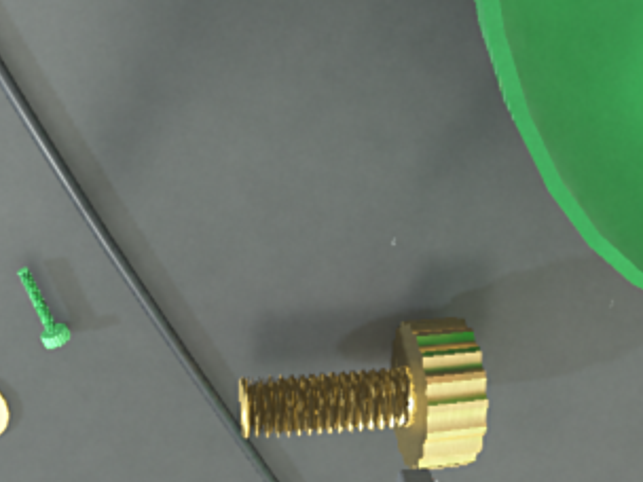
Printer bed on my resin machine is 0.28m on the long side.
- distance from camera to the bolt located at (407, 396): 0.18m
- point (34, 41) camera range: 0.15m
